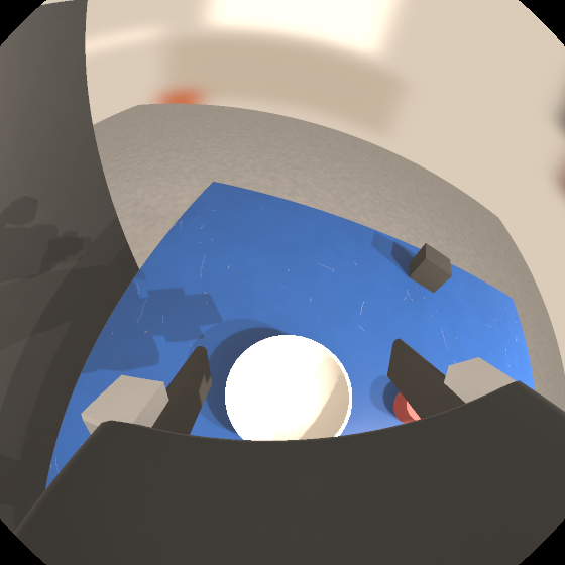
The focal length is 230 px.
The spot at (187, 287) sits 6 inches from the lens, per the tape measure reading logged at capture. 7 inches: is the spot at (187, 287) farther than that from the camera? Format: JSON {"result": false}
